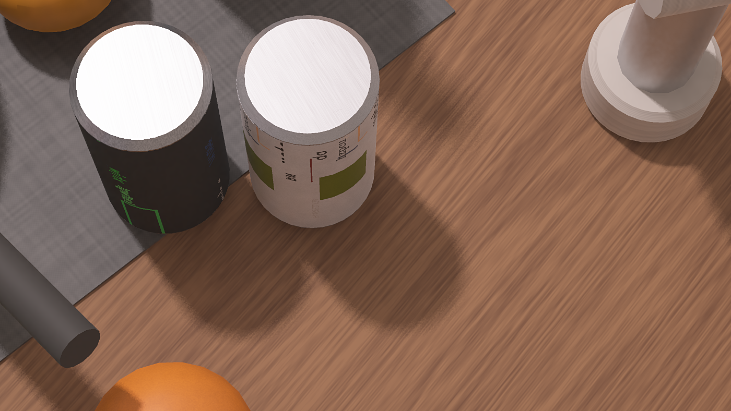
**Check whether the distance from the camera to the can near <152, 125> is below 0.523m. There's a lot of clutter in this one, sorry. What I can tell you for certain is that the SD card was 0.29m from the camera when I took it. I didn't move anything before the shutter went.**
No

